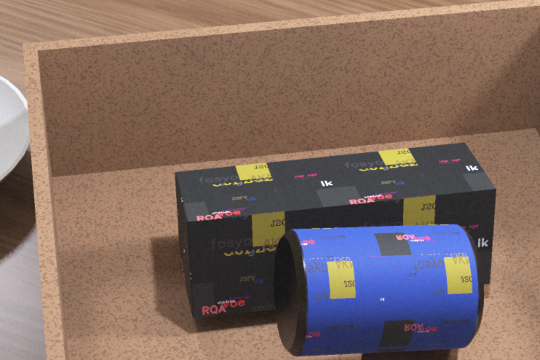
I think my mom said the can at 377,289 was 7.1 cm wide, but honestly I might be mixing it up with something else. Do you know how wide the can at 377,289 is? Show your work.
Distance from the camera ≈ 79.5 cm
Opposite edges: (376, 227), (380, 352)
Span in the image = √((380 - 376)² + (352 - 227)²) = 125 px
Focal length ≈ 1370 px
Real span = distance from the camera · span in the image / focal length = 79.5 · 125 / 1370 = 7.3 cm
